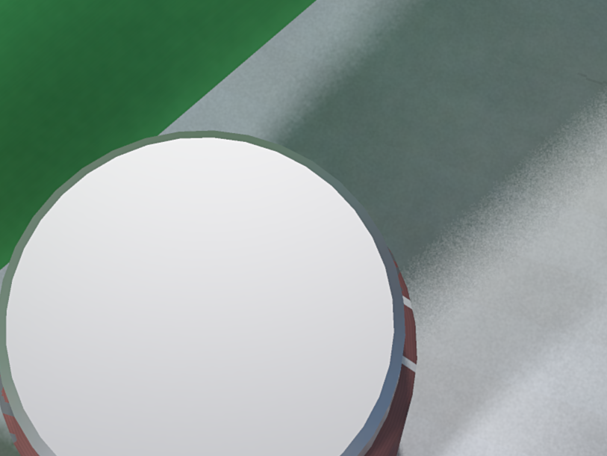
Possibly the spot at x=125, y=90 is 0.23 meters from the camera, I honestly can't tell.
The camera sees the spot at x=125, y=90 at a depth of 0.416 meters.
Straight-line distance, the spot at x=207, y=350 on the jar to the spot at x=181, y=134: 0.039 meters.
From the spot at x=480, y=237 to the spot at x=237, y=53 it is 0.069 meters.
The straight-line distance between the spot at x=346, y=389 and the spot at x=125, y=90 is 0.114 meters.
